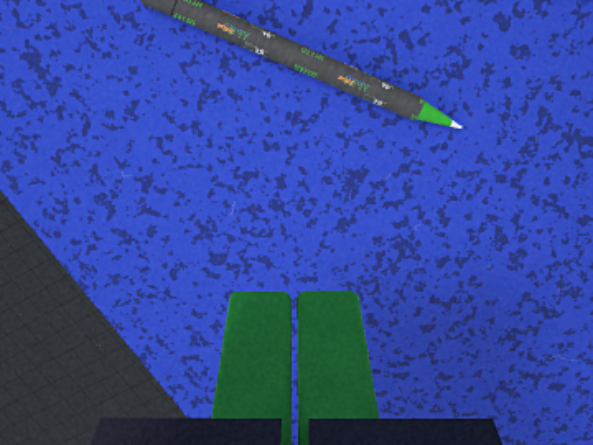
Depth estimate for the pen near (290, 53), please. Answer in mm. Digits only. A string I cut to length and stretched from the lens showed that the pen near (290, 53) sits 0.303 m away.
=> 303
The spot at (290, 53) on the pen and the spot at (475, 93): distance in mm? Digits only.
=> 96
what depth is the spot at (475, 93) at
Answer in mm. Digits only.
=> 323
